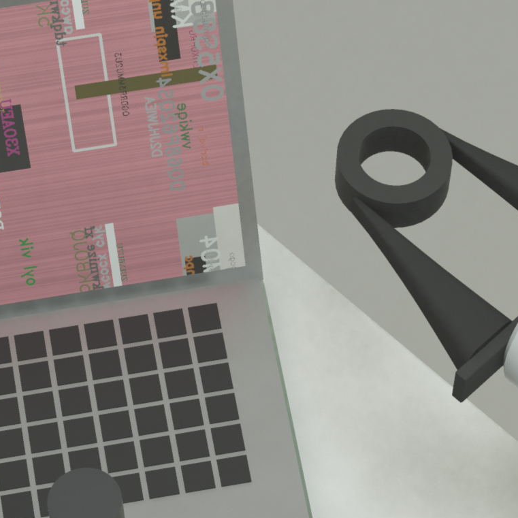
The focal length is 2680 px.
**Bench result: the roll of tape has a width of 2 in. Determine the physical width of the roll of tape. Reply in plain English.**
Width-wise, the roll of tape comes in at 2 in.

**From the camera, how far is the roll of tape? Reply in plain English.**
The camera is separated from the roll of tape by 47.5 in.

